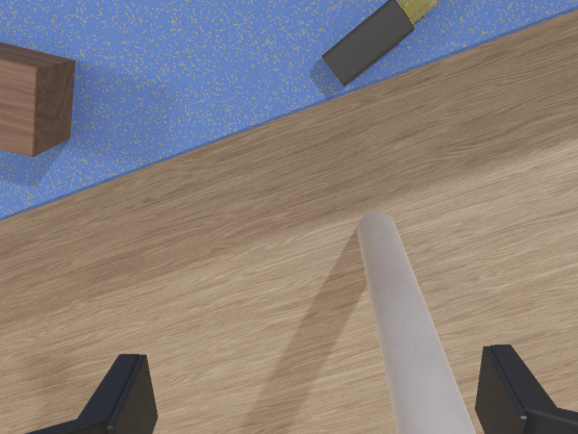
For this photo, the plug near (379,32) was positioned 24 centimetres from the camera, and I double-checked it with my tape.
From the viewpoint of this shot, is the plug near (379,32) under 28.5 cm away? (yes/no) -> yes
